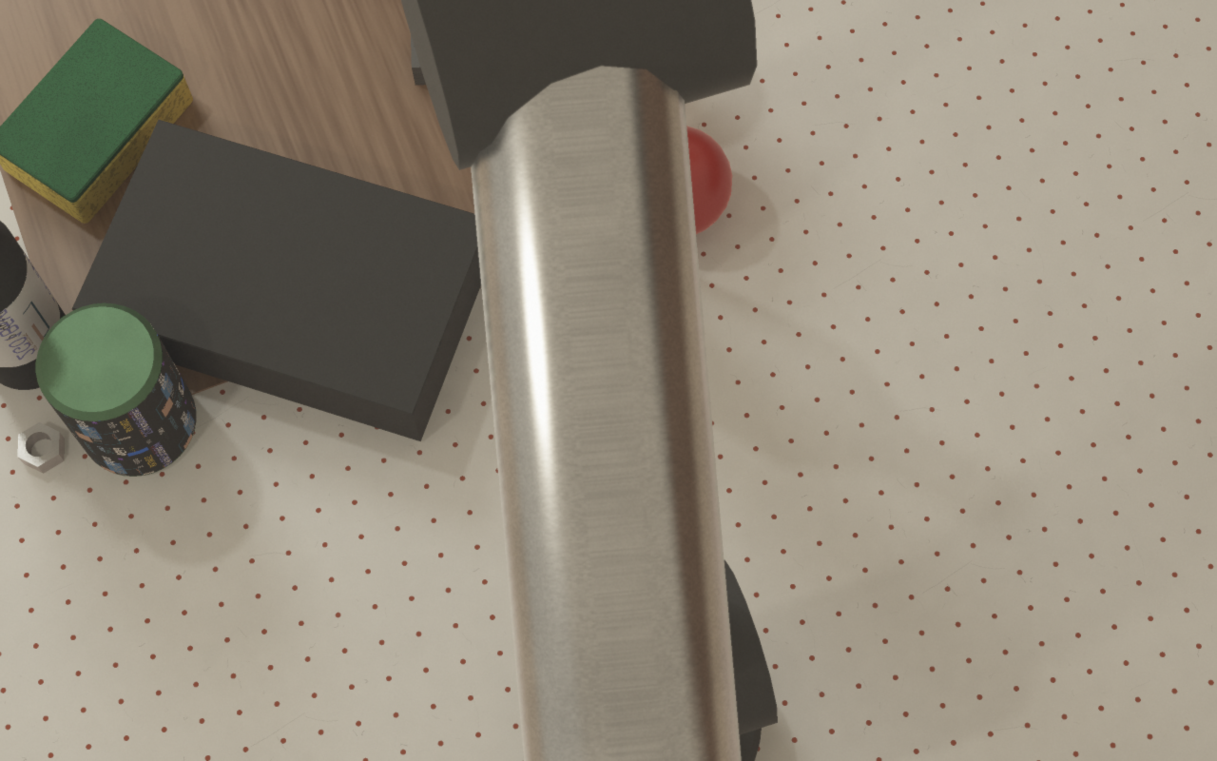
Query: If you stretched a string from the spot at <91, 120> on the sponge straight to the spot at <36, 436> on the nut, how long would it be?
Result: 0.7 feet
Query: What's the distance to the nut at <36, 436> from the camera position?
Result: 4.4 feet
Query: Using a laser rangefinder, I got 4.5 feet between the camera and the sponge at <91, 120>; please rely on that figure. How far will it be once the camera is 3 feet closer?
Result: 1.5 feet
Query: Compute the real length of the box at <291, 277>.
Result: 0.8 feet
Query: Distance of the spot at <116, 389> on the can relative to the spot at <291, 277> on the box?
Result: 0.5 feet
